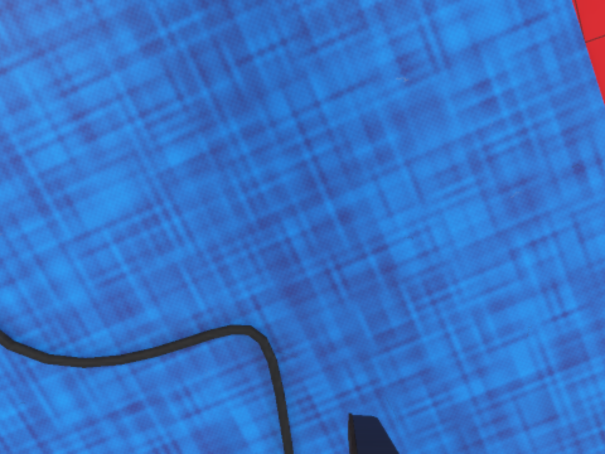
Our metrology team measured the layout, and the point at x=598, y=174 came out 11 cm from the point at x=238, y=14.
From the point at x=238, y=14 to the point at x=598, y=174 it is 11 cm.
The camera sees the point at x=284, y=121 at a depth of 15 cm.
